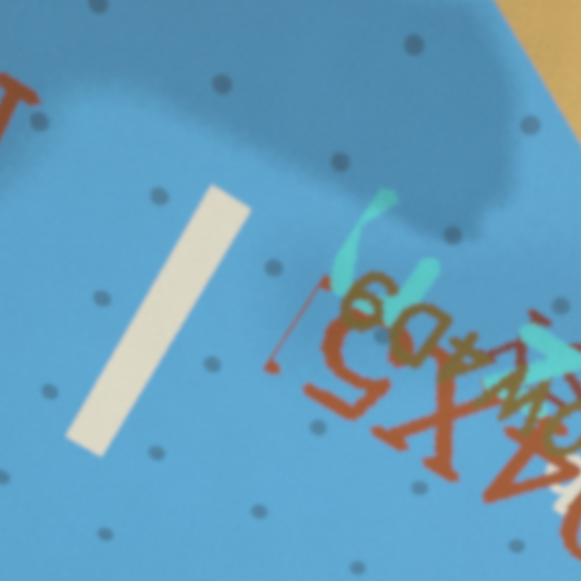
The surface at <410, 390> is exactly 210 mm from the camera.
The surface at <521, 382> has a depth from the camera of 205 mm.
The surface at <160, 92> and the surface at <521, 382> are 86 mm apart.
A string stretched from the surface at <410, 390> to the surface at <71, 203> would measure 73 mm.
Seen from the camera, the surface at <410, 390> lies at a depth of 210 mm.
